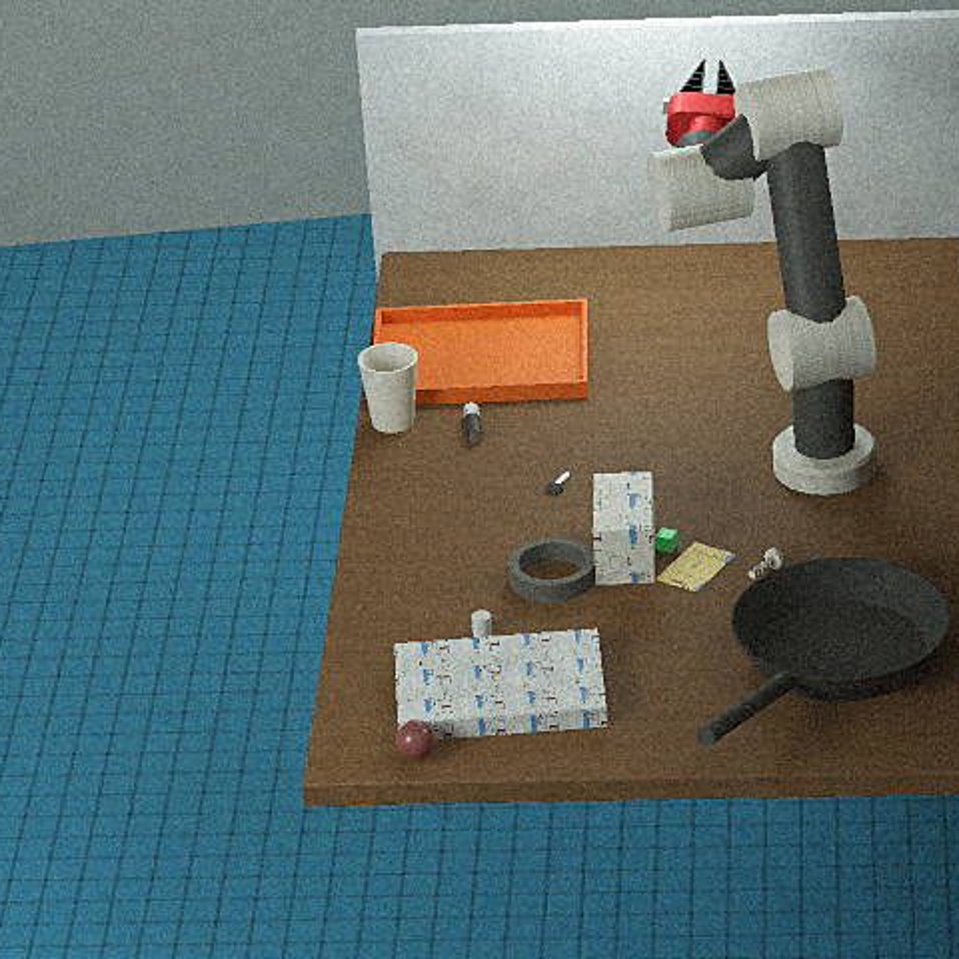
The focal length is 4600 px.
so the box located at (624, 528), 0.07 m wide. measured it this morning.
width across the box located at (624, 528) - 0.07 m.
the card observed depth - 5.42 m.
